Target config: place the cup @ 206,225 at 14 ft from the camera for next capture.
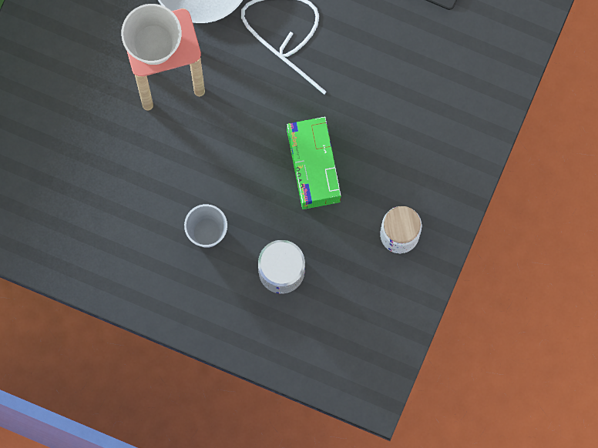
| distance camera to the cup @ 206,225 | 18 ft |
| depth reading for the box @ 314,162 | 18 ft |
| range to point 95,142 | 18 ft |
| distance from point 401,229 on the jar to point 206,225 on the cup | 1 ft |
